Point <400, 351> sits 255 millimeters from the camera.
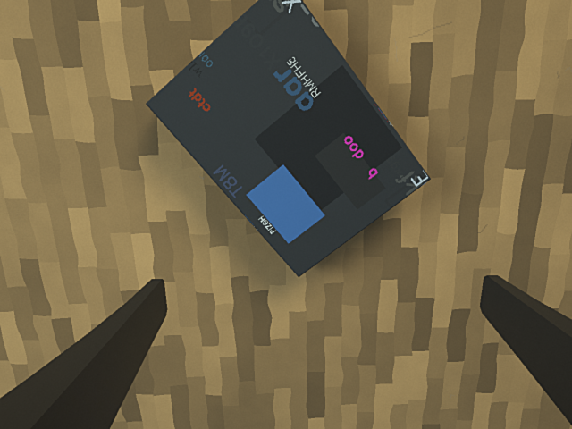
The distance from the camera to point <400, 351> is 255 millimeters.
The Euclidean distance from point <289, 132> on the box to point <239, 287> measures 103 millimeters.
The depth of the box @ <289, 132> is 190 millimeters.
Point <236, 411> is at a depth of 267 millimeters.
